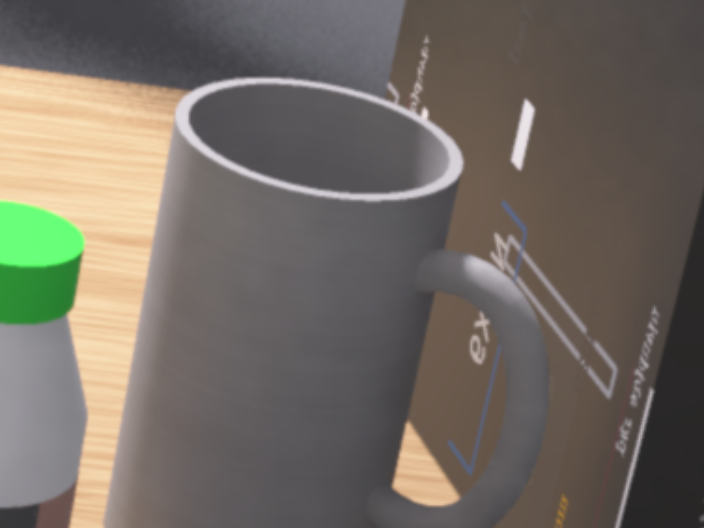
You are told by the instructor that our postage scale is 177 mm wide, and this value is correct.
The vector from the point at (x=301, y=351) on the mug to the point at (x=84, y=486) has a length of 96 mm.
